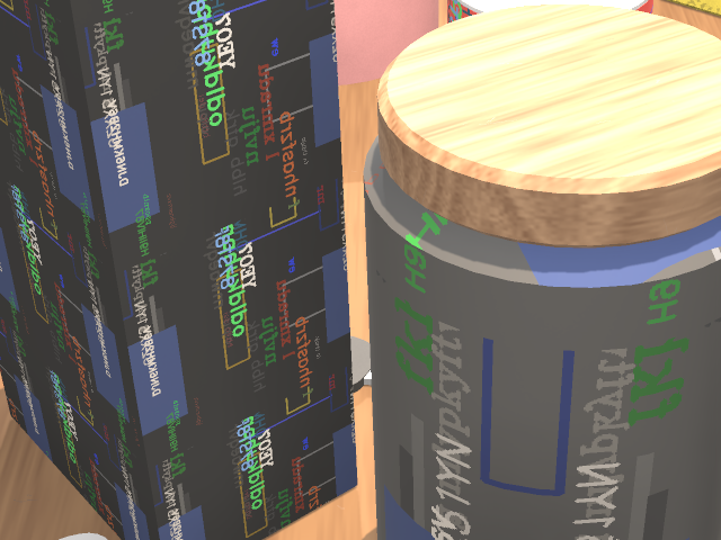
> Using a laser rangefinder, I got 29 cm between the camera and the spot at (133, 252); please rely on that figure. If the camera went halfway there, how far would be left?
14.5 cm
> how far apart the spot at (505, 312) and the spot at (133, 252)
8.5 cm
